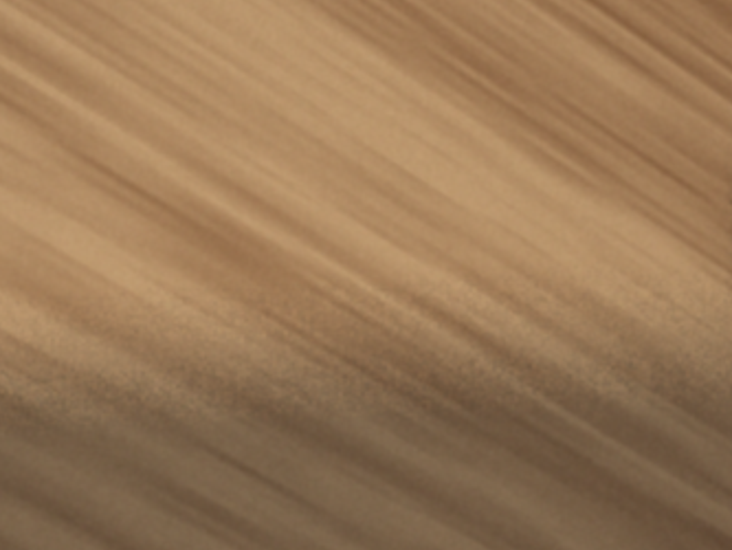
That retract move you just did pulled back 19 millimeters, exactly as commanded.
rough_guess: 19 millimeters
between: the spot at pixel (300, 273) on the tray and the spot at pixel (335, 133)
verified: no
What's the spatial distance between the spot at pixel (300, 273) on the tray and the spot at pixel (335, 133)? approximately 25 millimeters
